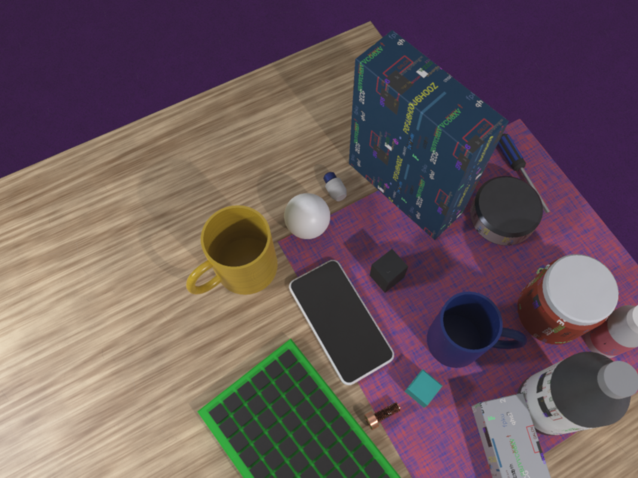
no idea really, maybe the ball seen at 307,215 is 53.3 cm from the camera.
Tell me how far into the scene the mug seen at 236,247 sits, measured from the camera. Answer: That's 72.4 cm.
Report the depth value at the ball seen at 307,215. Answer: Roughly 68.3 cm from the viewpoint.
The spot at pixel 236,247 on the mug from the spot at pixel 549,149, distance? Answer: Straight line: 129.9 cm.
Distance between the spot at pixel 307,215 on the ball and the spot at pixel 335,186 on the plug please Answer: 7.3 cm or so.
